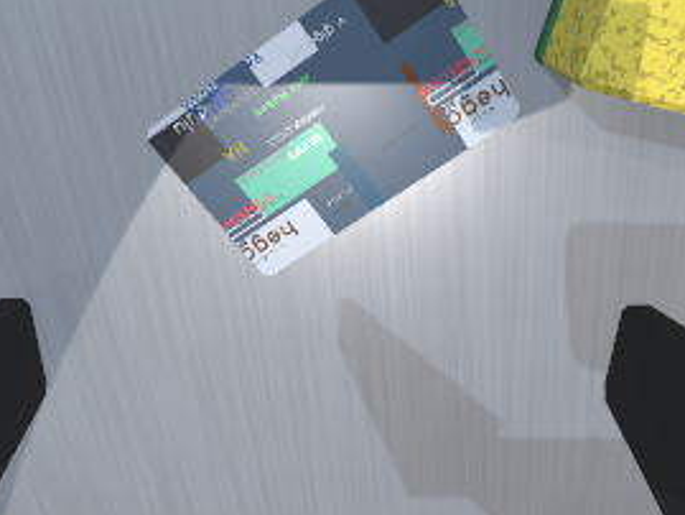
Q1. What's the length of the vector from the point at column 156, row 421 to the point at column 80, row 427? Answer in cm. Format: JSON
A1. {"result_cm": 2.5}

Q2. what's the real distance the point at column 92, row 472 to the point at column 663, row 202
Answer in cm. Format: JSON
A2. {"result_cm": 20.1}

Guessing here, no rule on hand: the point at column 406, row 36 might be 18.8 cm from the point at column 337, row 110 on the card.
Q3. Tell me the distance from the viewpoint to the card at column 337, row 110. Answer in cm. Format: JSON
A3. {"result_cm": 16.7}

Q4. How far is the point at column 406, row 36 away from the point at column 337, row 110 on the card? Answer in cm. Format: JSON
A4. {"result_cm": 2.6}

